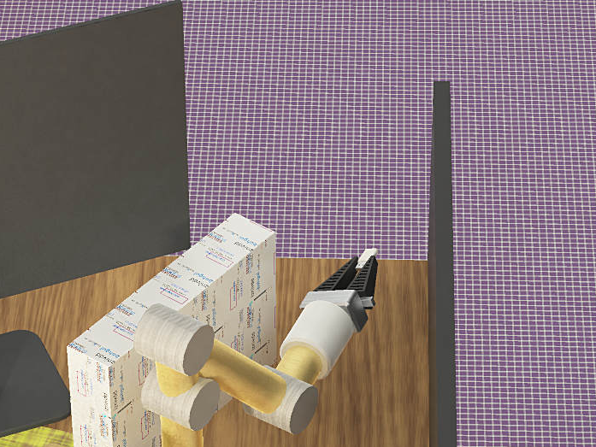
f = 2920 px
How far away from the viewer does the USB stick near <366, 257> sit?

11.4 feet.

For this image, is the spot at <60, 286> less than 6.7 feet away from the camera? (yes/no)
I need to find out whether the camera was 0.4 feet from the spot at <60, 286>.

No.

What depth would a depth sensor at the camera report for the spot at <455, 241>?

16.5 feet.

